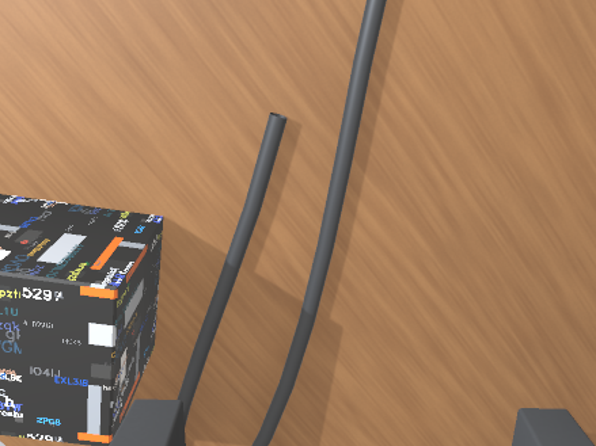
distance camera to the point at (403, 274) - 0.221 m.
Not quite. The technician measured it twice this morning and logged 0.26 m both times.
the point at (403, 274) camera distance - 0.26 m.
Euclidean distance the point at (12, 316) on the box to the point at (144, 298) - 0.054 m.
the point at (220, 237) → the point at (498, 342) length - 0.14 m.
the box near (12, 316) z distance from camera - 0.189 m.
